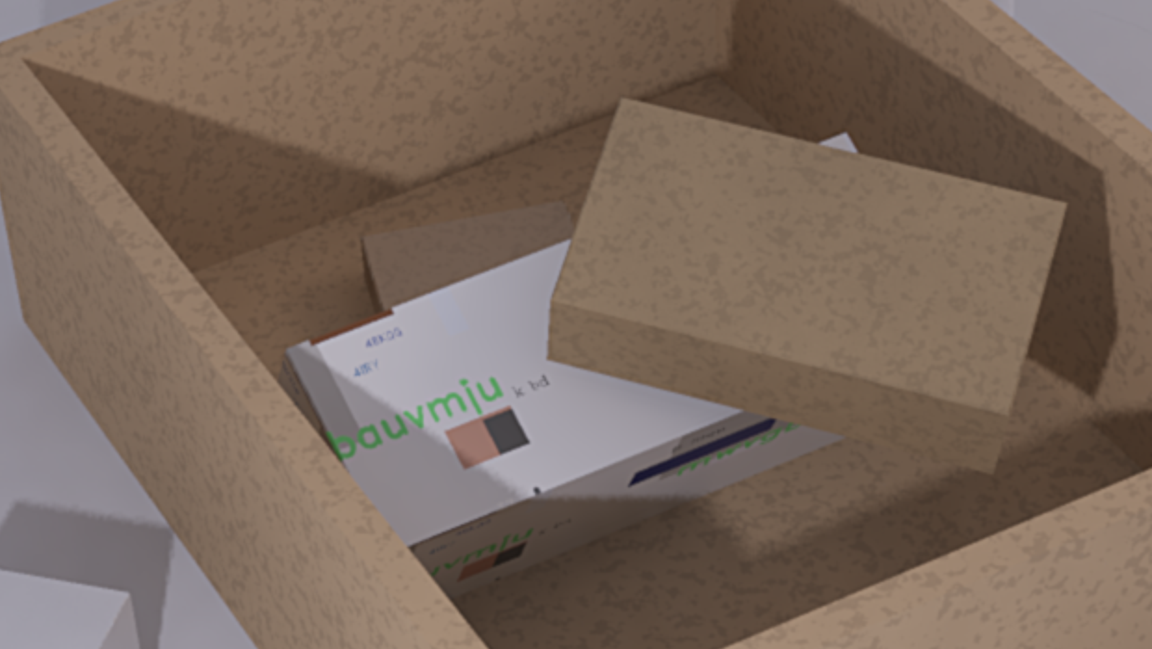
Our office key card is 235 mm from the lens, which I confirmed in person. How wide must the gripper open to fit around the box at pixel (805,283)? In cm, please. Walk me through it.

Distance from the camera: about 109.2 cm
Edges: (766, 416), (834, 149)
Span in pixels = sqrt((834 - 766)^2 + (416 - 149)^2) = 276 px
Focal length: about 3520 px
Actual span = distance from the camera * span in pixels / focal length = 109.2 * 276 / 3520 = 8.6 cm
